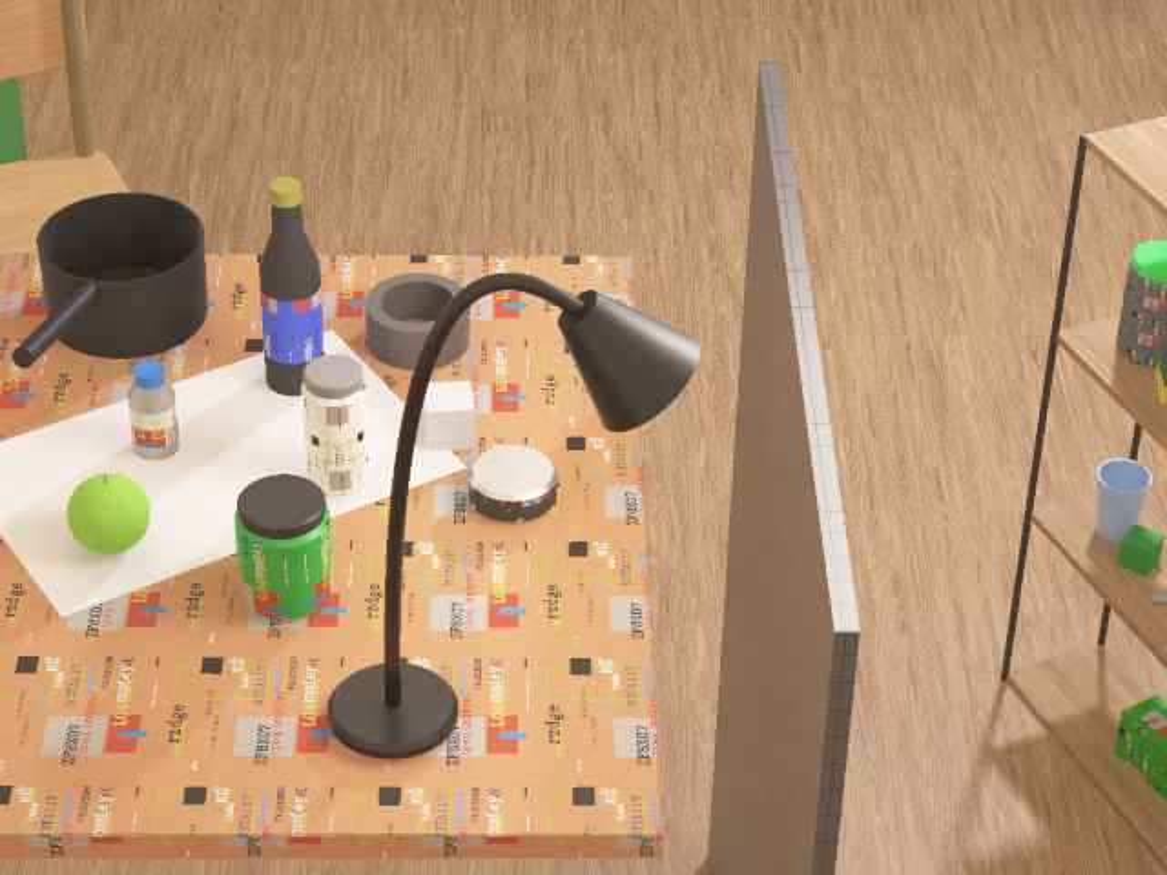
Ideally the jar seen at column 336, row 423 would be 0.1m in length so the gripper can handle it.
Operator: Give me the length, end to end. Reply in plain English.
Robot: The overall length of the jar seen at column 336, row 423 works out to 0.14m.
